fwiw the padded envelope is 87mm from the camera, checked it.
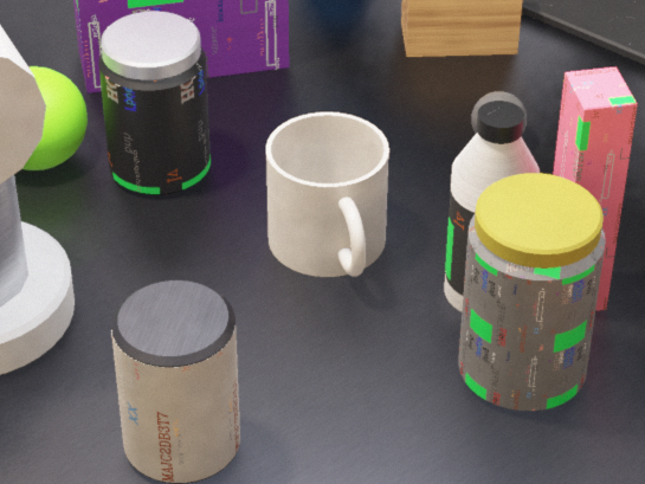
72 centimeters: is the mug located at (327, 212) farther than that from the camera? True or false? true
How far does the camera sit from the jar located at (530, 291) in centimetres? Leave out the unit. 101
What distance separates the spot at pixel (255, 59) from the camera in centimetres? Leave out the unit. 136.9
